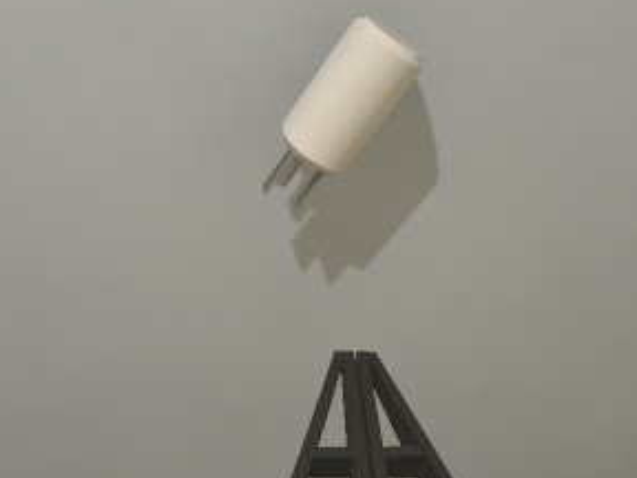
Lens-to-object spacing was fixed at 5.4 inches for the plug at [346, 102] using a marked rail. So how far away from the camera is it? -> 5.4 inches
